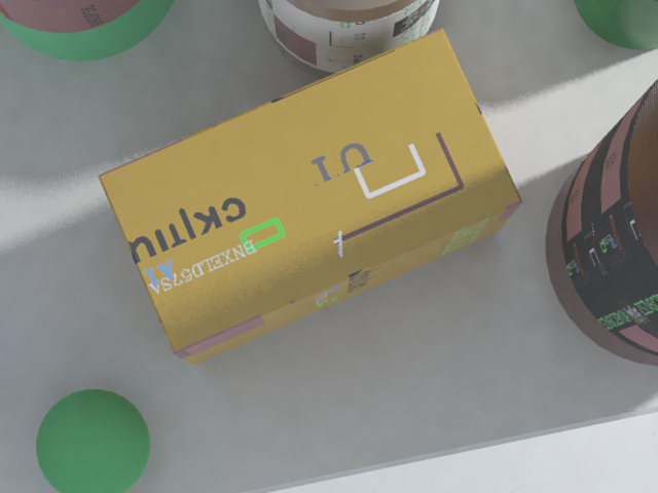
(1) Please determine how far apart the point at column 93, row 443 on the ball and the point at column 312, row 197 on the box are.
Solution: 4.5 inches.
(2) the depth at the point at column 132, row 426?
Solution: 20.4 inches.
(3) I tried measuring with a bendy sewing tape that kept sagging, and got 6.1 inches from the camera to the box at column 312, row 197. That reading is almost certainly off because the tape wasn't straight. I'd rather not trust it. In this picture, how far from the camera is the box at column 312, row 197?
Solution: 19.1 inches.
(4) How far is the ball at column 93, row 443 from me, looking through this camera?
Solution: 20 inches.
